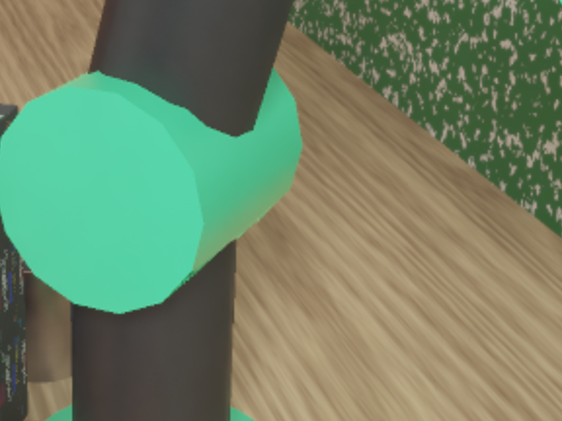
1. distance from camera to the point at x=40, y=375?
About 86.5 cm
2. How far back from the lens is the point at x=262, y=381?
About 88.7 cm
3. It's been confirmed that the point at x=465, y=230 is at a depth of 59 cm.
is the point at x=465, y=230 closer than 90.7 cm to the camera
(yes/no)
Yes
